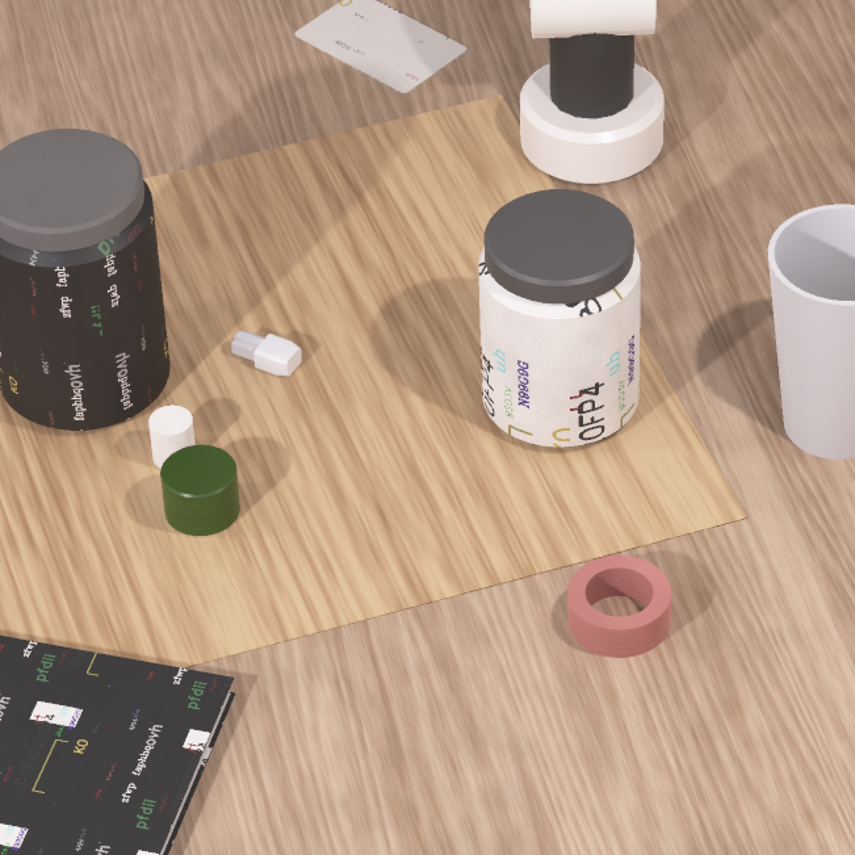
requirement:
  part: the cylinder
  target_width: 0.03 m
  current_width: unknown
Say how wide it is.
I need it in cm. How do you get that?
Depth: about 177.9 cm
Edge pixels: (163, 493), (238, 487)
Size in pixels = sqrt((238 - 163)^2 + (493 - 487)^2) = 75 px
Focal length: about 3700 px
Actual size = depth * size in pixels / focal length = 177.9 * 75 / 3700 = 3.6 cm
